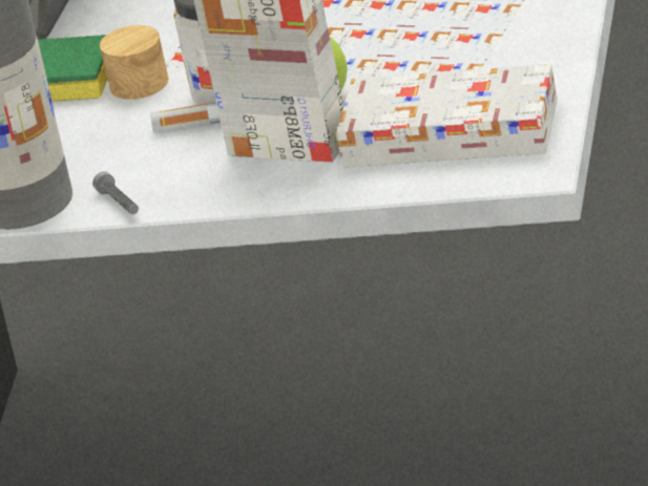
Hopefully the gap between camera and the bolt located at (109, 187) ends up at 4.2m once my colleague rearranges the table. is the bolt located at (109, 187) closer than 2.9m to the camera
No
